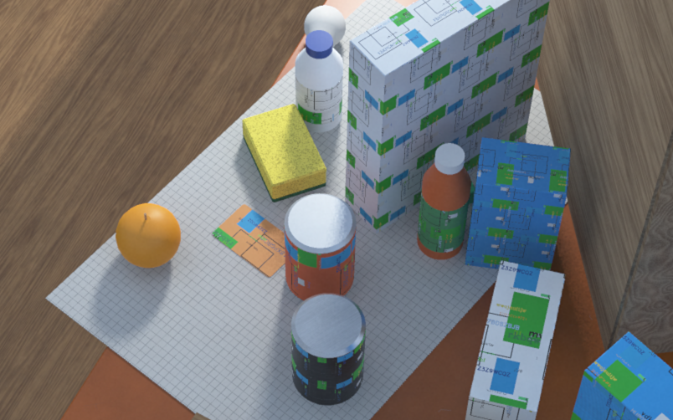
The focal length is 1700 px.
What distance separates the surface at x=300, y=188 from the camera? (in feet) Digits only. 6.2
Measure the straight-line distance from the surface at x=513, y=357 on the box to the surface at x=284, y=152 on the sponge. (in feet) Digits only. 1.2
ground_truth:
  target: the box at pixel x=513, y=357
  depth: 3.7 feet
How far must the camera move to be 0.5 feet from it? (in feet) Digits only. 3.2
